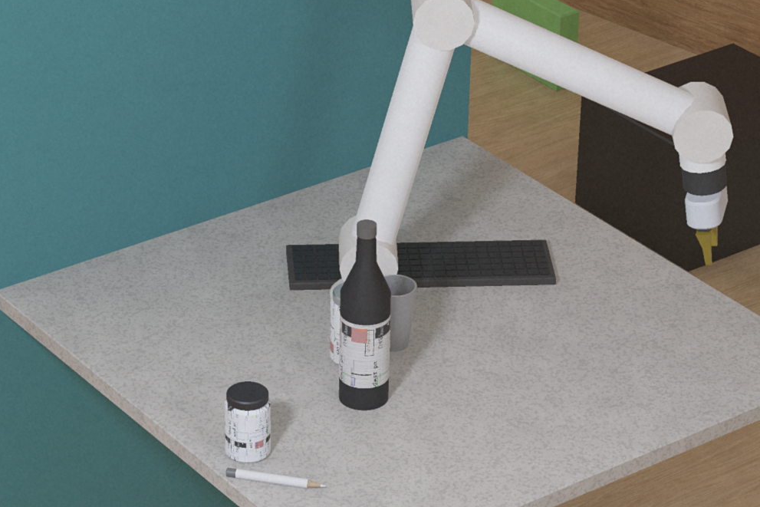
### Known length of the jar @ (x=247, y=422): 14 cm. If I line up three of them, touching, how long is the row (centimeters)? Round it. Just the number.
42

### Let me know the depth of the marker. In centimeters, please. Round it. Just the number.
488

